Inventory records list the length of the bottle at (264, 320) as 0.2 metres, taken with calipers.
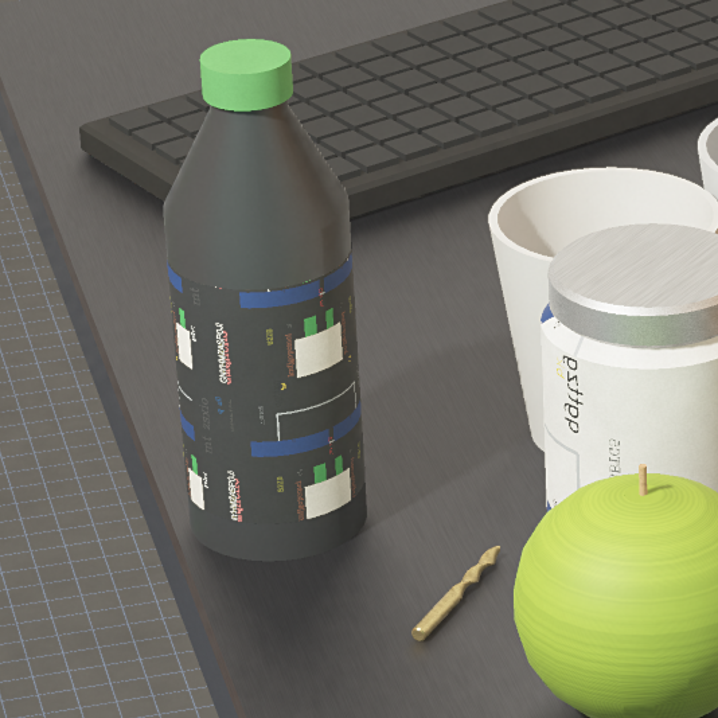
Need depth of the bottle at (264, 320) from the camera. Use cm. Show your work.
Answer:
Physical span = 20.0 cm (your figure)
Opposite edges: (242, 39), (284, 559)
Apparent span = sqrt((284 - 242)^2 + (559 - 39)^2) = 522 px
Focal length: about 3860 px
Distance = focal length * physical span / apparent span = 3860 * 20.0 / 522 = 147.9 cm
